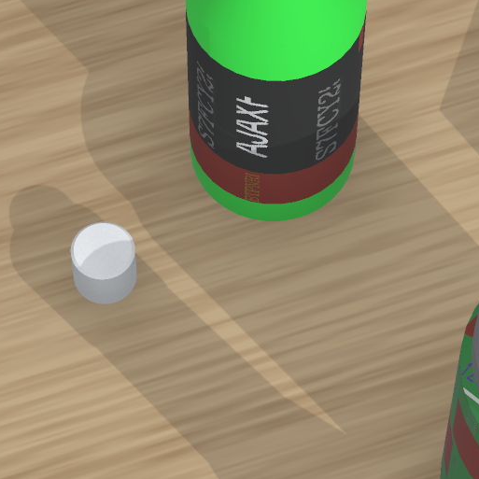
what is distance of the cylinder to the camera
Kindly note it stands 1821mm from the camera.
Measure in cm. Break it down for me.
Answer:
Distance = 182.1 cm (given)
Answer: 182.1 cm
